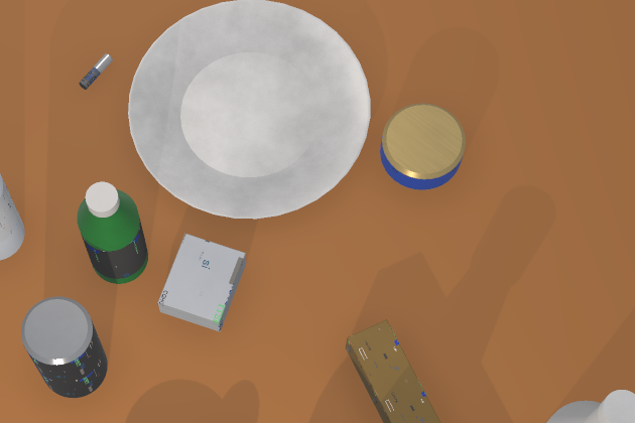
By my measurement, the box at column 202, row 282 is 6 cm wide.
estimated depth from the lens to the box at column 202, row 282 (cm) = 116
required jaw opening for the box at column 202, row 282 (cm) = 6
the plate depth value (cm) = 123
